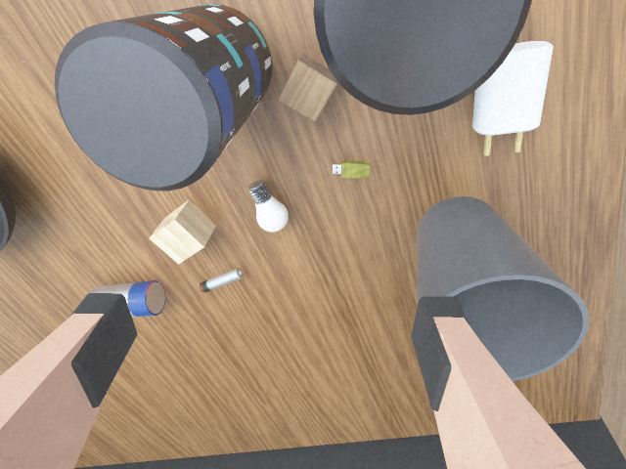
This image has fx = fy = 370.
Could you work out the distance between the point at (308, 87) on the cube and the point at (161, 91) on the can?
The point at (308, 87) on the cube and the point at (161, 91) on the can are 0.11 m apart.
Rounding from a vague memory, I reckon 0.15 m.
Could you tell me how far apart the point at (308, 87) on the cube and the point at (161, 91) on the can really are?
Taking depth into account, the point at (308, 87) on the cube and the point at (161, 91) on the can are 0.11 m apart.
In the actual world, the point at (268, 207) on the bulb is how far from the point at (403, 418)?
Between the point at (268, 207) on the bulb and the point at (403, 418), the distance is 0.34 m.
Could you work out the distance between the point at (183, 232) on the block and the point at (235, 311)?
A straight line from the point at (183, 232) on the block to the point at (235, 311) would be 0.12 m long.
